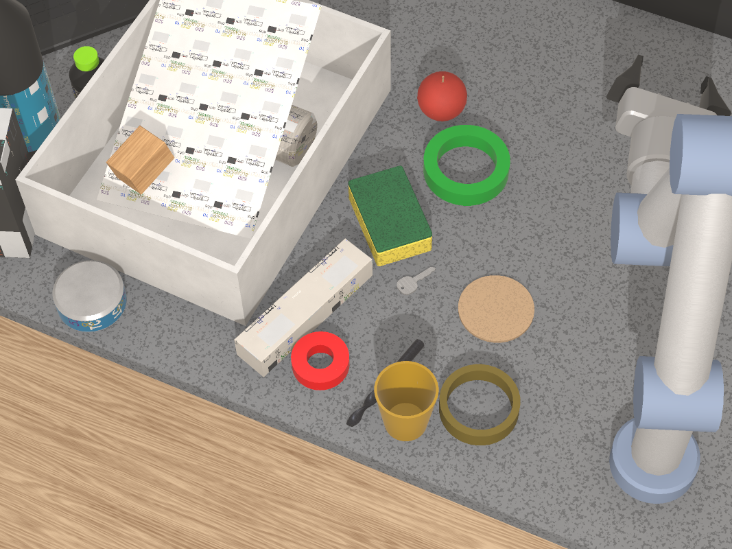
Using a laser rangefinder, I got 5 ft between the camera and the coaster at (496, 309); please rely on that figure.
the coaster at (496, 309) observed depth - 5 ft
